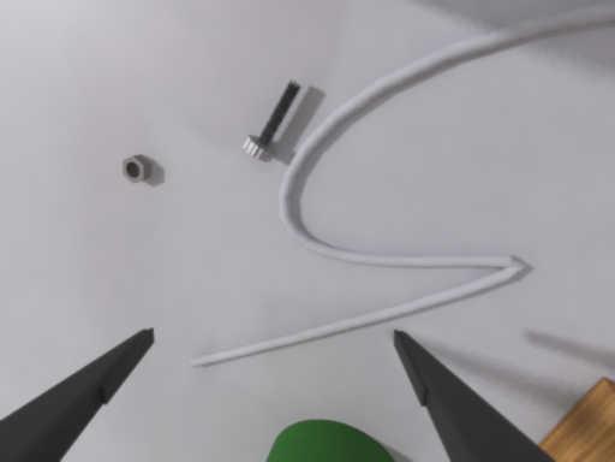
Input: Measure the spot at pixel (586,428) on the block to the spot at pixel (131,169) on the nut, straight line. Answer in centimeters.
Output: 24.8 centimeters
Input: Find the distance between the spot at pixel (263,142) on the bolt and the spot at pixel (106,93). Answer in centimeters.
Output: 9.3 centimeters
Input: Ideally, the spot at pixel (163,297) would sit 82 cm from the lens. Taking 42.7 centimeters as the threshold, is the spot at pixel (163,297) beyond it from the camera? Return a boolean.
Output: False
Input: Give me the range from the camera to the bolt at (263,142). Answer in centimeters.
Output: 17 centimeters
